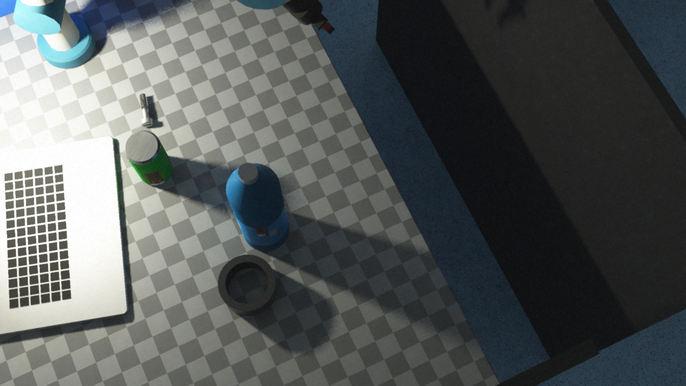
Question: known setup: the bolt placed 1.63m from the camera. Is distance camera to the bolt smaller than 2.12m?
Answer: Yes

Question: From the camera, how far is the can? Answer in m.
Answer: 1.49m

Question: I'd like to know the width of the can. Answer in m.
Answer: 0.06m

